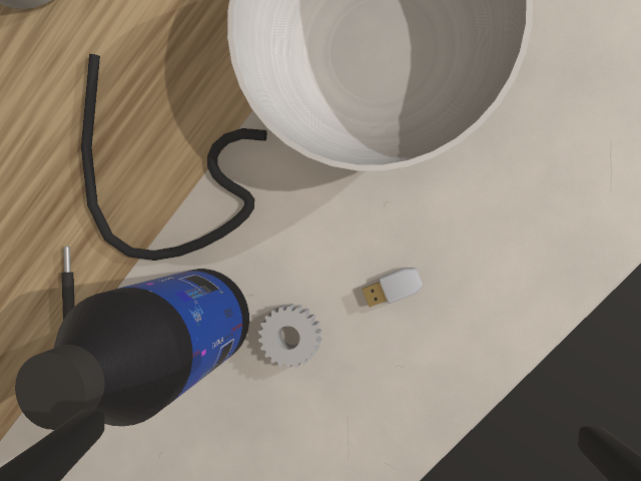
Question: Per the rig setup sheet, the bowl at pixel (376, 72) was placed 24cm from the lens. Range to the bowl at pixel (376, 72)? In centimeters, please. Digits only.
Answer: 24

